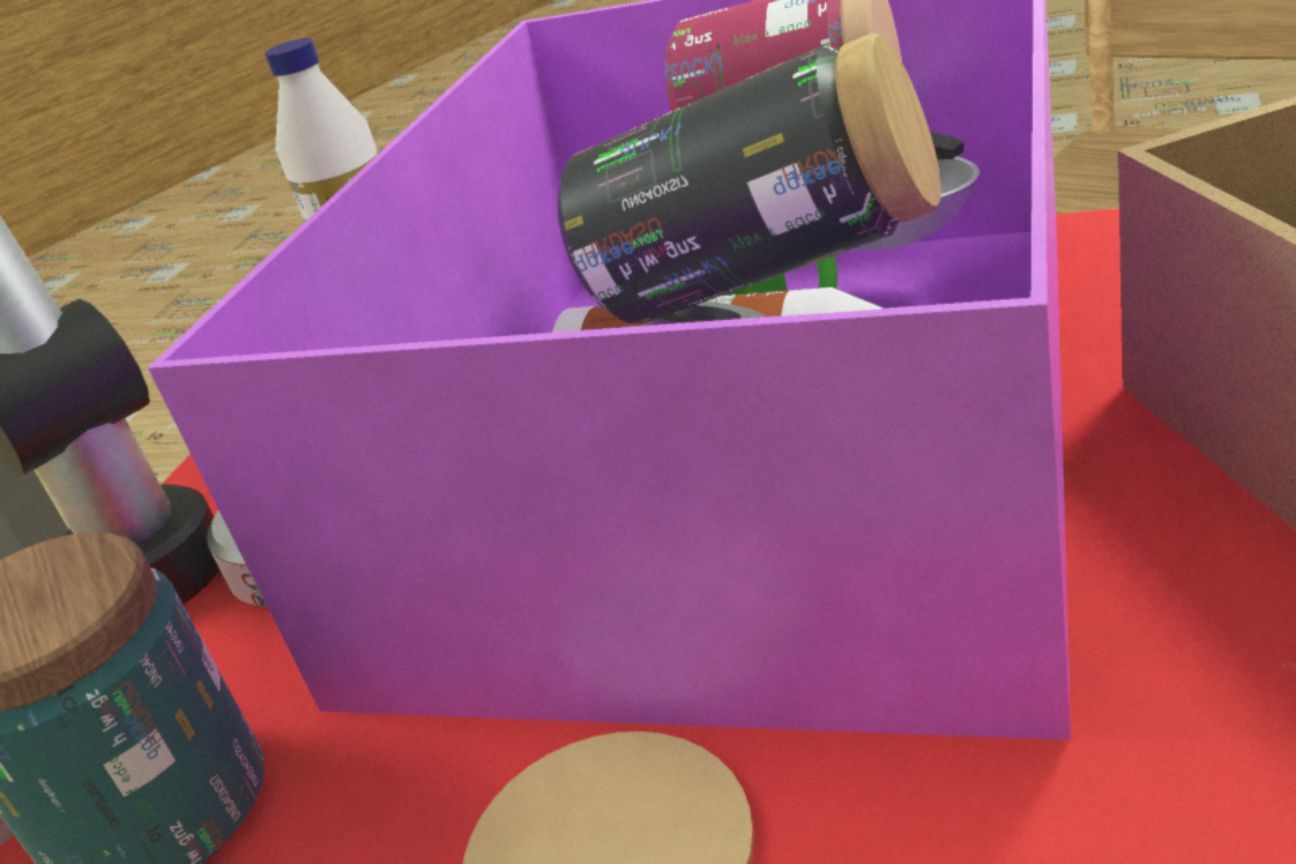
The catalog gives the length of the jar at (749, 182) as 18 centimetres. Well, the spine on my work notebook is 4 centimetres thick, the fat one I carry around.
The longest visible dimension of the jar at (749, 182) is 18 centimetres.
